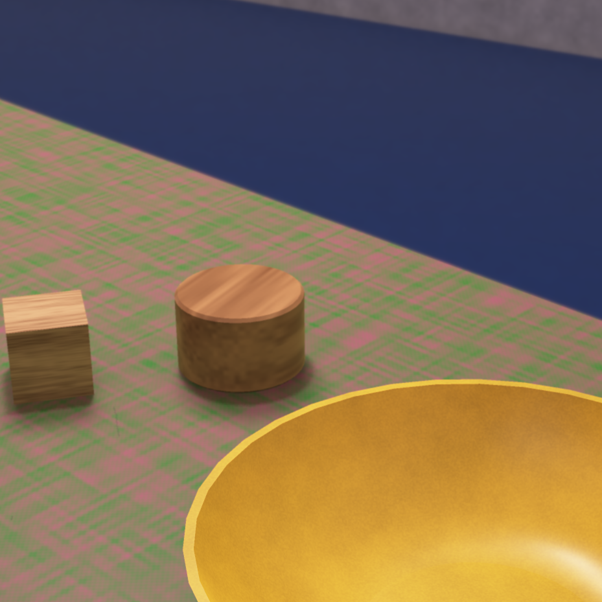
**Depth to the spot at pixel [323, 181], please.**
307 cm.

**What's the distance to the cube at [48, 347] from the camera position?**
54.7 cm.

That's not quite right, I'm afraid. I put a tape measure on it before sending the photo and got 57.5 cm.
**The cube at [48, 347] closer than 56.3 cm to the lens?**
No.

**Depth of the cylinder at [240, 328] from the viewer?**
57.4 cm.

